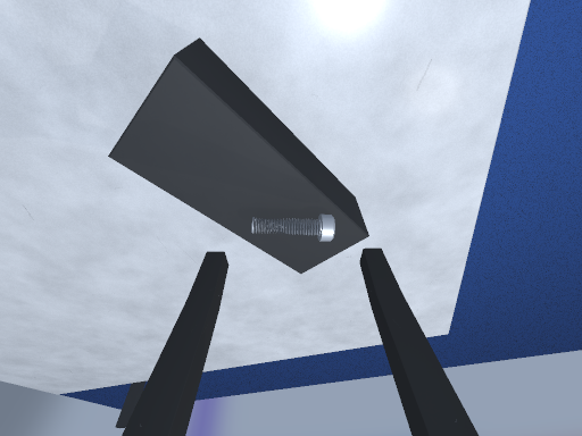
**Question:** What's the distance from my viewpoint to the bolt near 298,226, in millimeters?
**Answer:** About 140 millimetres

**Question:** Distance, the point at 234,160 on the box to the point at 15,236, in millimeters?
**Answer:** About 228 millimetres

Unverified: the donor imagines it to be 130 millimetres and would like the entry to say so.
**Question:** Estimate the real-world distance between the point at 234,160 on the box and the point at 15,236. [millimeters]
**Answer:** About 228 millimetres

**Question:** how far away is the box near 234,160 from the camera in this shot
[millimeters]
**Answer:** About 122 millimetres

